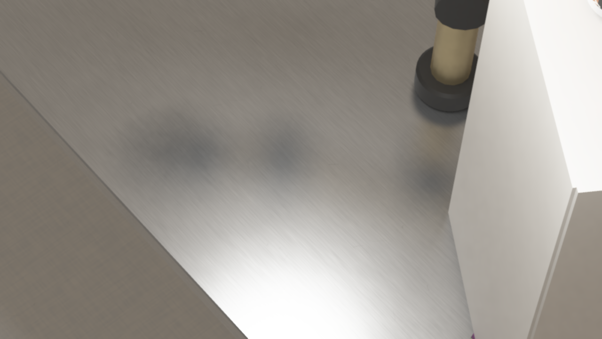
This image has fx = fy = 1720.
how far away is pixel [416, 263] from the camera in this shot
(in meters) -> Its depth is about 2.03 m.
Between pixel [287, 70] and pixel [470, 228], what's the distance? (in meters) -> Roughly 0.37 m in a straight line.
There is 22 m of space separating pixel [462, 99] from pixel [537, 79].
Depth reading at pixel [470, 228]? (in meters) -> Roughly 1.95 m from the viewpoint.
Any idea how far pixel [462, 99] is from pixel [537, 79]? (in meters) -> I think there's been a mix-up: it looks like 0.57 m, not 22 m.
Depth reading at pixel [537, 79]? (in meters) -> It's roughly 1.56 m from the lens.
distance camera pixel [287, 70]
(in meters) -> Looks like 2.18 m.
